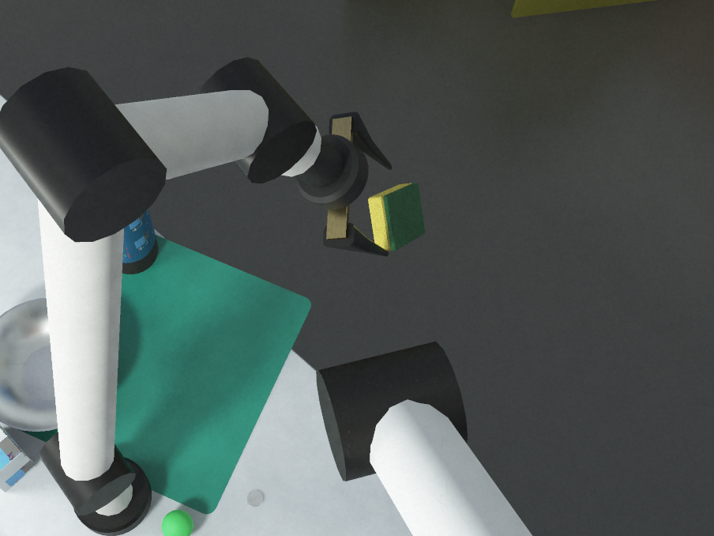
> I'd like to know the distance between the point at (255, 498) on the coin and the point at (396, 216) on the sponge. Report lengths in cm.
44.1 centimetres
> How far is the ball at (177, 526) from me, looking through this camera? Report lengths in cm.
121.4 centimetres
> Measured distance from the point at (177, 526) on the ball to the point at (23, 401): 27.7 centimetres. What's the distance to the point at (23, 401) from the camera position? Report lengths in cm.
129.5 centimetres
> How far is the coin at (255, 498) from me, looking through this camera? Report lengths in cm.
127 centimetres
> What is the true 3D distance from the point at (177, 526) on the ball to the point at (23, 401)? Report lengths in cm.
27.7 centimetres
